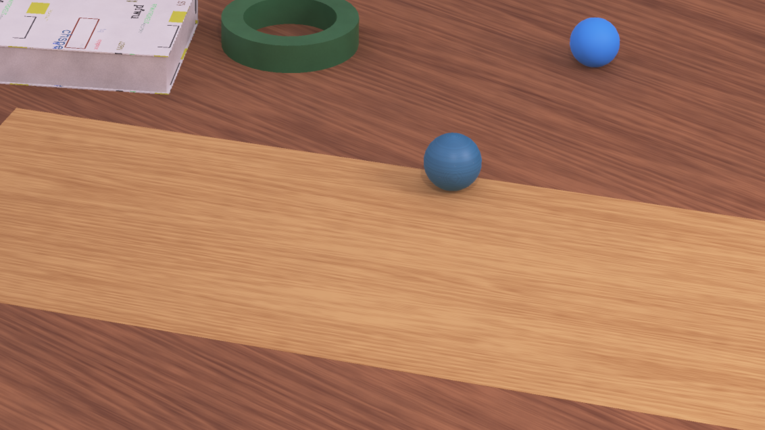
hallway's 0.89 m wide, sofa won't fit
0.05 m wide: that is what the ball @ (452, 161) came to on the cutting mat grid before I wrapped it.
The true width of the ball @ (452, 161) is 0.05 m.
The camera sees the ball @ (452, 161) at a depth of 2.58 m.
